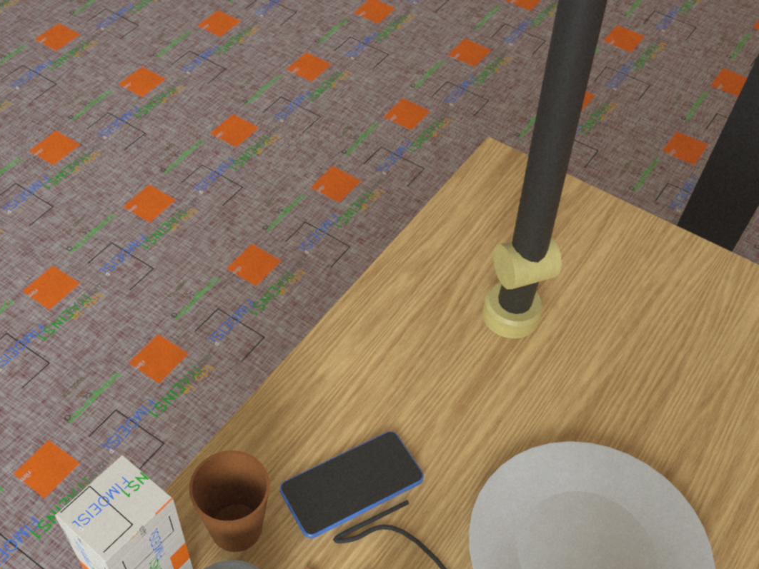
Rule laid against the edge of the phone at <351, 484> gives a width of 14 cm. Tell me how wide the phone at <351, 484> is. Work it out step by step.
Actual size ≈ 14.0 cm, as given
So the width is 14.0 cm.
